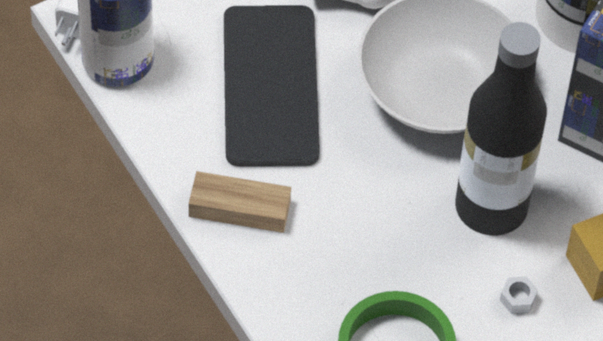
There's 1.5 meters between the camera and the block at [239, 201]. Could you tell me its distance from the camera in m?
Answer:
The answer is 1.5 meters.
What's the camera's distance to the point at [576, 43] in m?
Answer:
It's 1.57 meters away.
